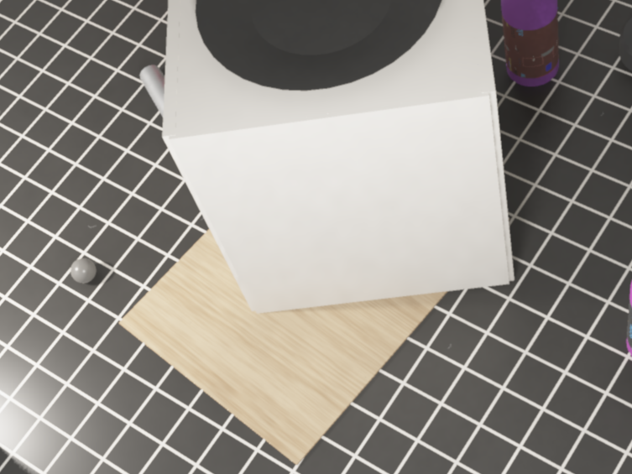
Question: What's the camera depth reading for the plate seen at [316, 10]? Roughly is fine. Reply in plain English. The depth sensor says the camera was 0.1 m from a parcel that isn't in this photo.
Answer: The camera is separated from the plate seen at [316, 10] by 1.07 m.

